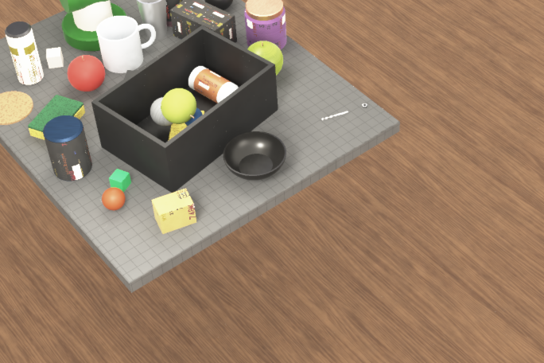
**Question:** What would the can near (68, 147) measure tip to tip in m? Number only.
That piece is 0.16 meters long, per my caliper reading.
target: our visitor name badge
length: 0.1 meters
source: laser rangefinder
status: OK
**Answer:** 0.16

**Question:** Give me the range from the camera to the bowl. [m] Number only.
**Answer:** 2.71

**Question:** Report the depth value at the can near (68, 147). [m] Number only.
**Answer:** 2.58

